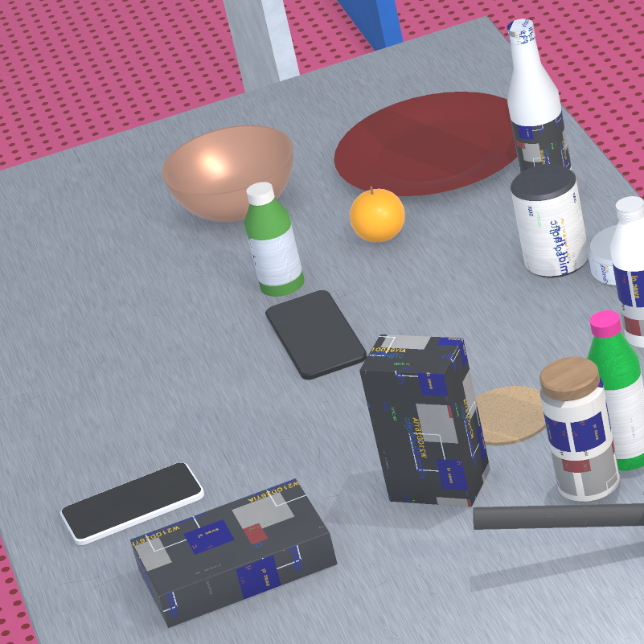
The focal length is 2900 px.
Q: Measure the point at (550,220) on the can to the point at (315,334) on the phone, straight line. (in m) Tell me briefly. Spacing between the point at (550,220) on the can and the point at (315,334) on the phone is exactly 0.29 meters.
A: I get 0.29 meters.
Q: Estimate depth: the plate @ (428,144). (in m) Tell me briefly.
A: It's 3.54 meters away.
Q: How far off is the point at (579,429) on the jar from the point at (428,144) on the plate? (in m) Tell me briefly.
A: Straight line: 0.79 meters.
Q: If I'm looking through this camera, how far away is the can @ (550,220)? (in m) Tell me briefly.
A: It's 3.2 meters away.
